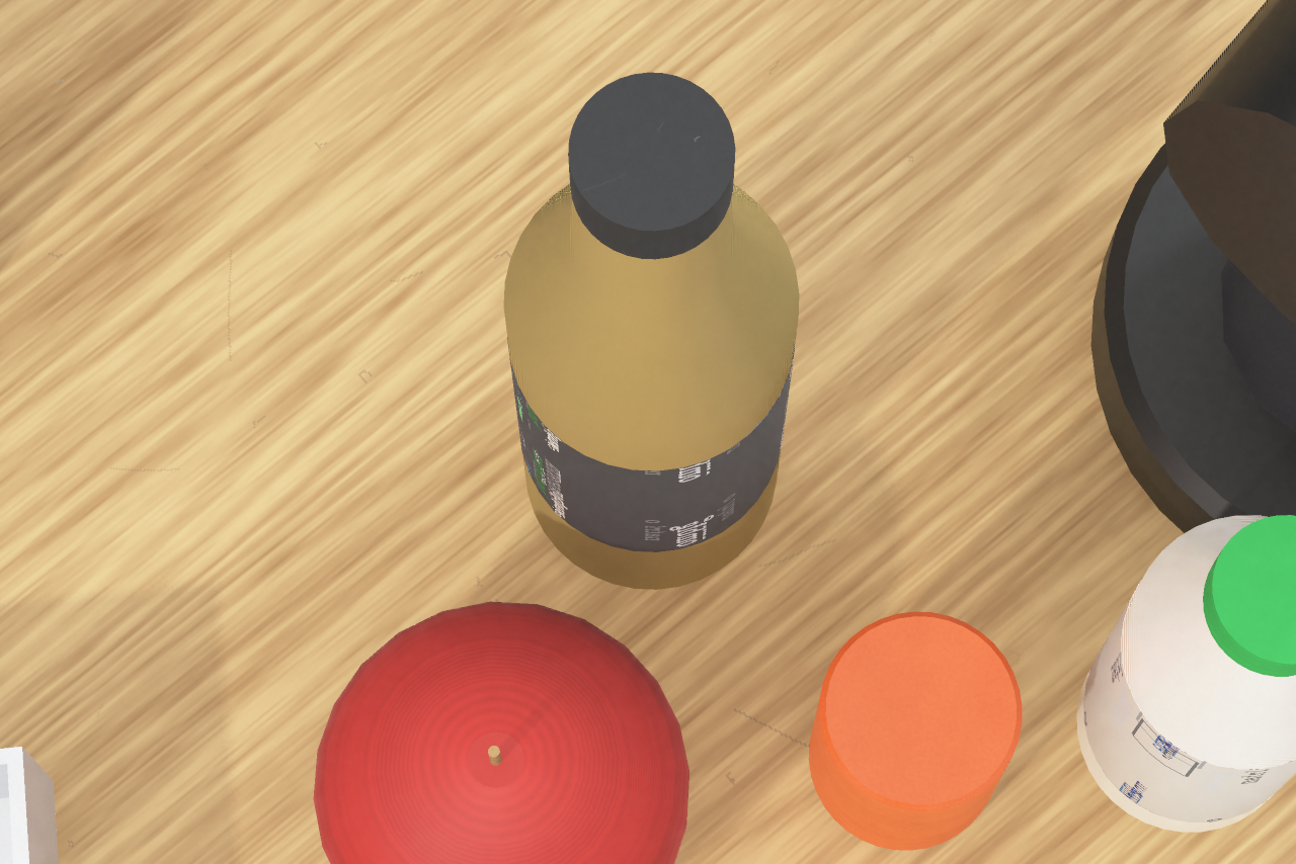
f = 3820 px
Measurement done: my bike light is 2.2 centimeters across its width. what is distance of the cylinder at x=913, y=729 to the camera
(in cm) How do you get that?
True size ≈ 4.3 cm
Edge pixels: (818, 708), (1013, 754)
Apparent size = √((1013 − 818)² + (754 − 708)²) = 200 px
Depth = focal length × true size ÷ apparent size = 3820 × 4.3 ÷ 200 = 82.1 cm
